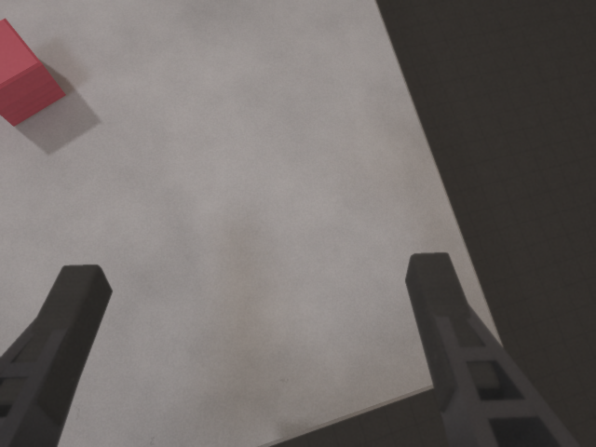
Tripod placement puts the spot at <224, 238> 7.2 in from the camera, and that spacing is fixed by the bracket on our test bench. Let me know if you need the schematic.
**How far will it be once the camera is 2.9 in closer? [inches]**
That would be 4.3 in.

